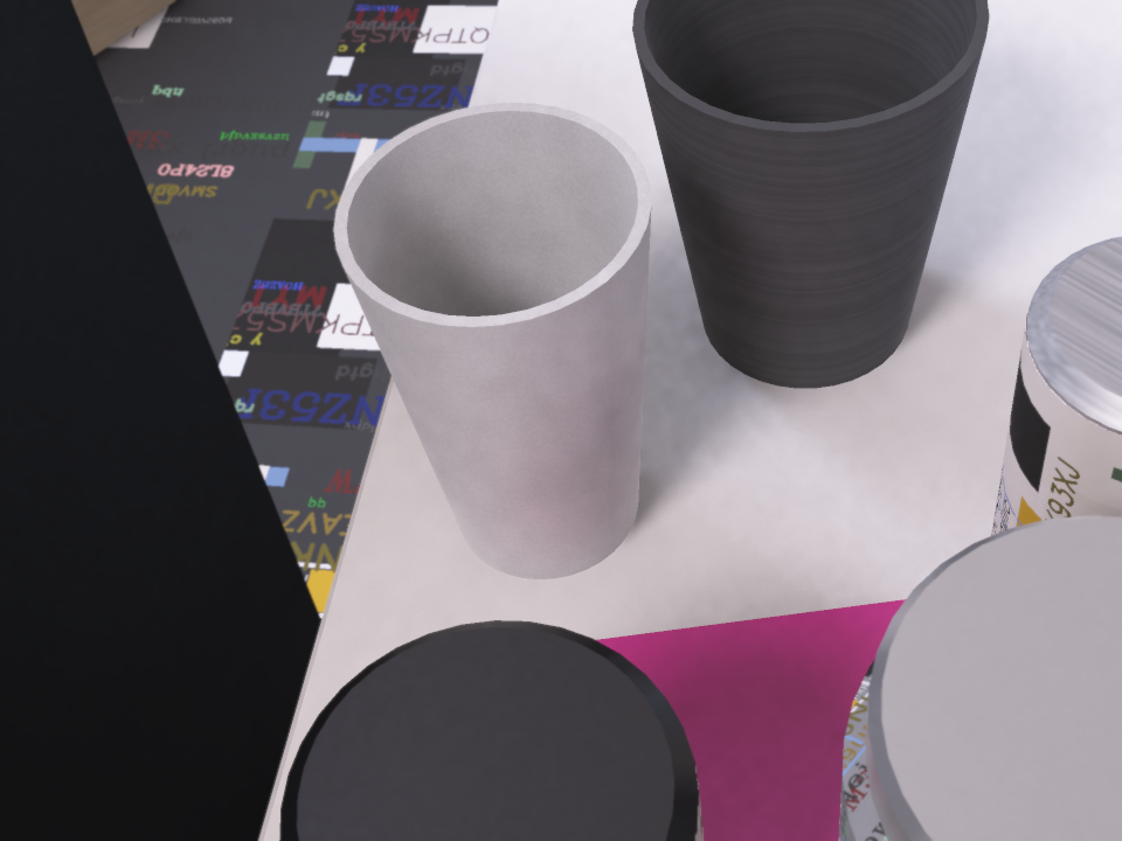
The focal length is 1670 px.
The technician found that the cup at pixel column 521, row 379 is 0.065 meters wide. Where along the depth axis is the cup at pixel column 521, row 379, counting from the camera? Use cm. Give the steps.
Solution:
Actual size: about 6.5 cm (given)
Edges: (373, 334), (644, 345)
Size in pixels = sqrt((644 - 373)^2 + (345 - 334)^2) = 271 px
Distance = focal length * actual size / size in pixels = 1670 * 6.5 / 271 = 40.1 cm
